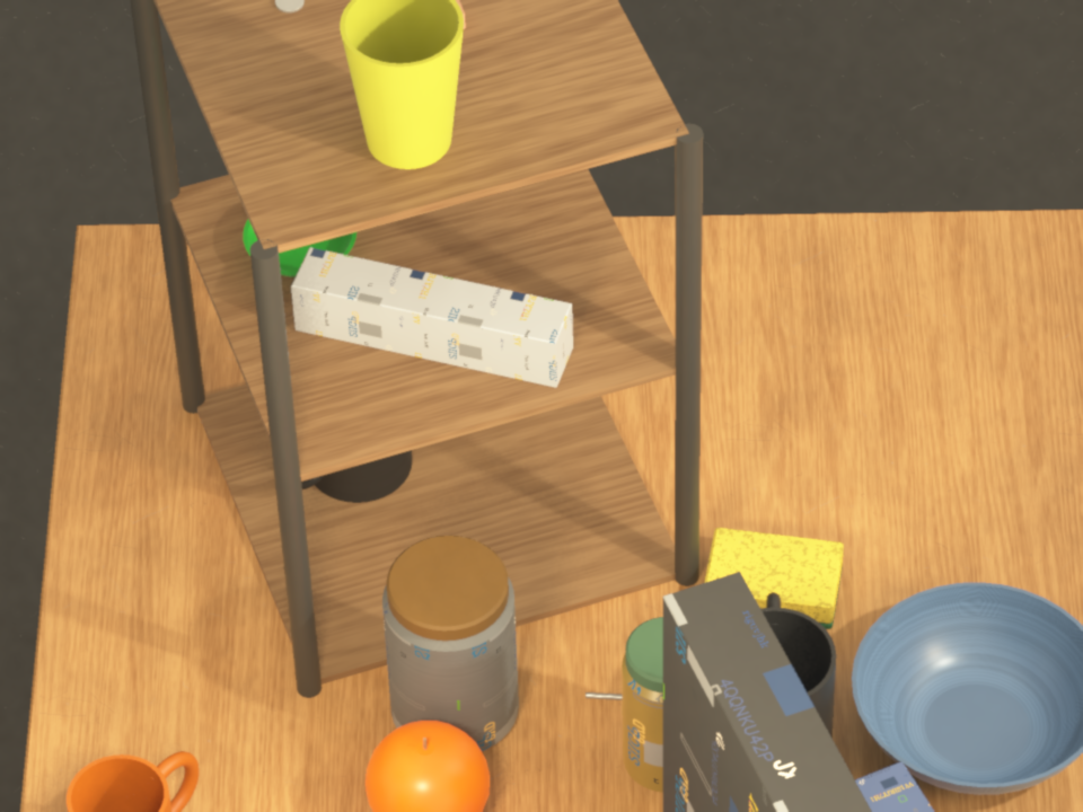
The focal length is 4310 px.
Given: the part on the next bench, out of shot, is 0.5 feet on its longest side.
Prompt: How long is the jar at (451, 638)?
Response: 0.4 feet

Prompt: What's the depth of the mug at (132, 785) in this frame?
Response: 9.5 feet

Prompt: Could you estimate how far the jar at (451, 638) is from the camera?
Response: 9.4 feet

